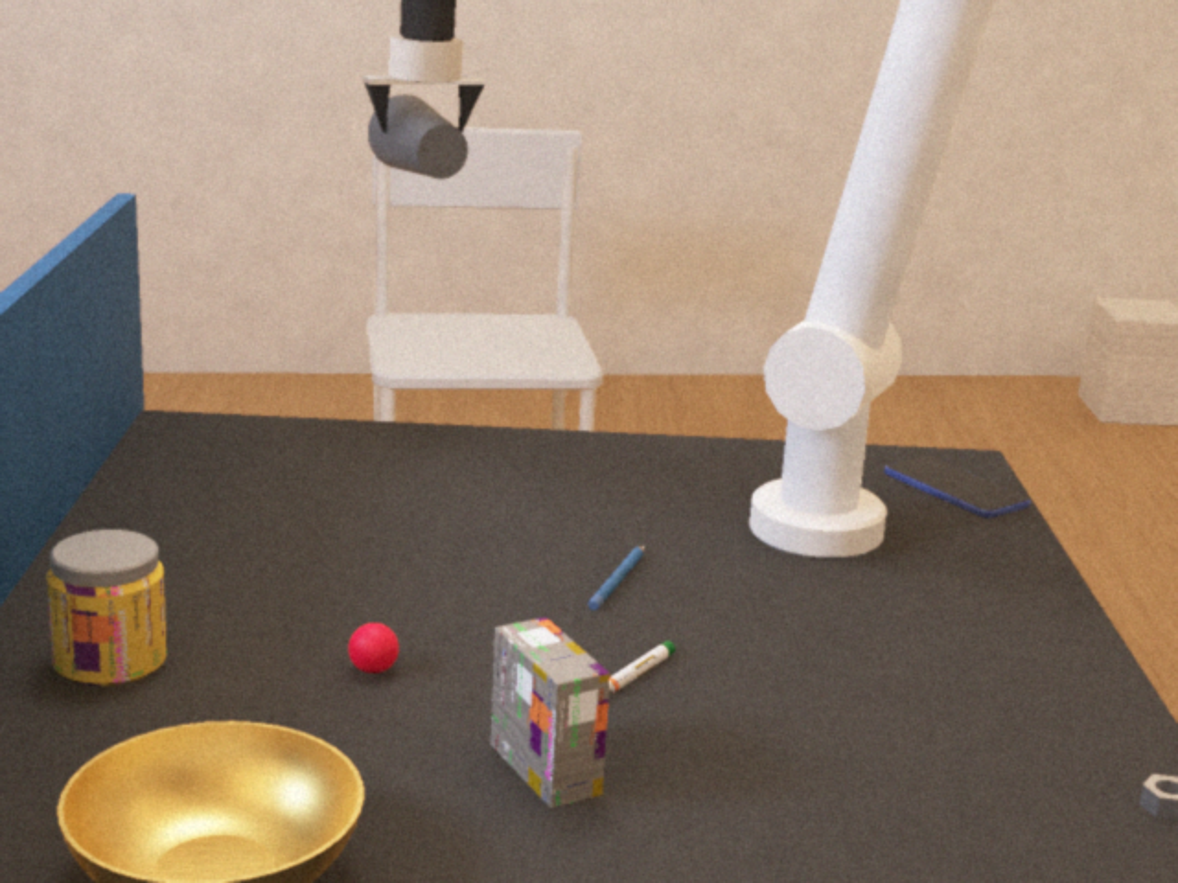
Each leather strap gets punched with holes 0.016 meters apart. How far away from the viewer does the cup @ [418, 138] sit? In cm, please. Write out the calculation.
True size: about 9.1 cm
Edge pixels: (389, 120), (454, 174)
Size in the image = sqrt((454 - 389)^2 + (174 - 120)^2) = 85 px
Focal length: about 1730 px
Depth = focal length * true size / size in the image = 1730 * 9.1 / 85 = 185.2 cm
